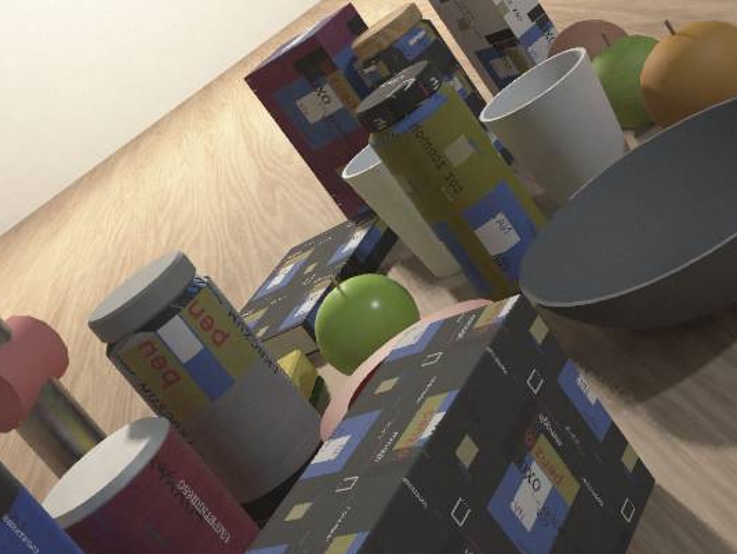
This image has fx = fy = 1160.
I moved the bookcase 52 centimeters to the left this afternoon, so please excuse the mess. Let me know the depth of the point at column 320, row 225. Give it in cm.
117 centimeters

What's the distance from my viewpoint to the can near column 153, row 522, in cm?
51 centimeters

